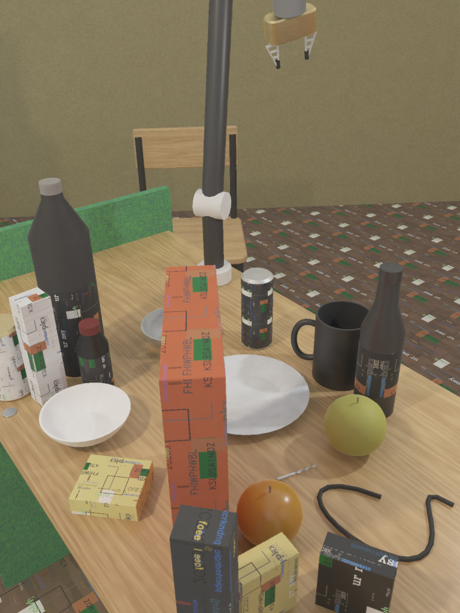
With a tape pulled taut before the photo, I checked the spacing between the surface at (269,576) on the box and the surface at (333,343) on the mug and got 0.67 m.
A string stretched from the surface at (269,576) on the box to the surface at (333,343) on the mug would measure 0.67 m.
